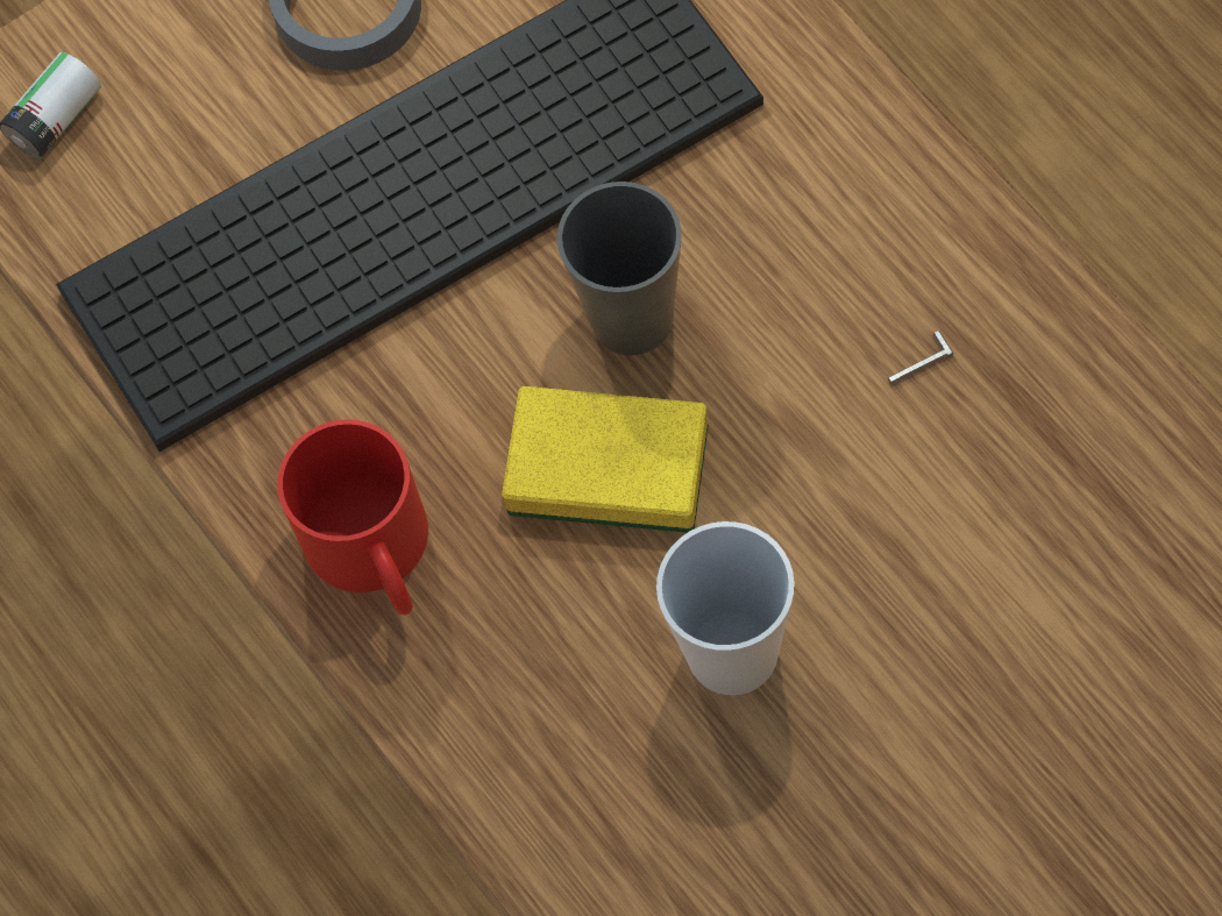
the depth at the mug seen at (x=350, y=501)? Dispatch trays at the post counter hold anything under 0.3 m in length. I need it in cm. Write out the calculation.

Actual size ≈ 10.4 cm
Edge pixels: (323, 423), (382, 588)
Apparent size = √((382 - 323)² + (588 - 423)²) = 175 px
Focal length ≈ 2960 px
Depth = focal length × actual size / apparent size = 2960 × 10.4 / 175 = 175.9 cm
